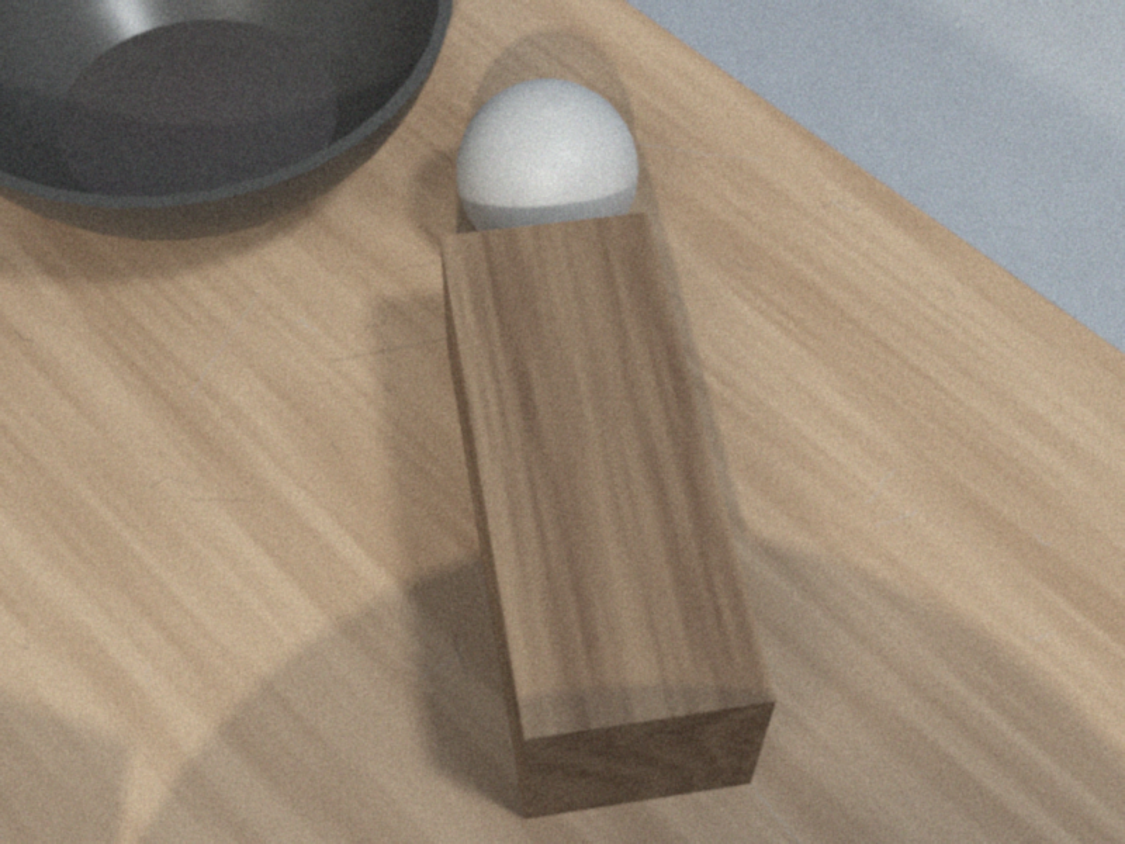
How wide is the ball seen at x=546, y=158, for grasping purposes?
About 3.7cm.
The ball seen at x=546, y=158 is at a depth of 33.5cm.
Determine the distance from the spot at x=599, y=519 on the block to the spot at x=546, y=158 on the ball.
About 8.7cm.
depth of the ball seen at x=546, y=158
33.5cm.
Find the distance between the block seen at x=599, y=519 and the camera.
About 28.6cm.
